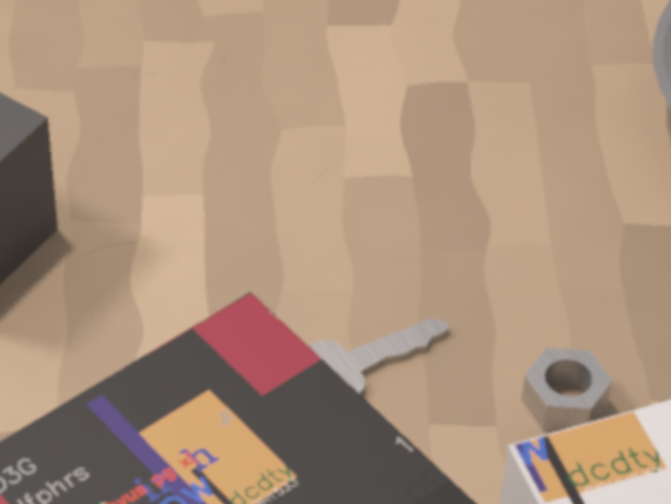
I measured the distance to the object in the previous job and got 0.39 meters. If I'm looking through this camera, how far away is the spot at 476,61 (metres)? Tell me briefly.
The distance between the lens and the spot at 476,61 is 0.672 meters.

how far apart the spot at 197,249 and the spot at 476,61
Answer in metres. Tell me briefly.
As the crow flies, the spot at 197,249 to the spot at 476,61 is 0.111 meters.

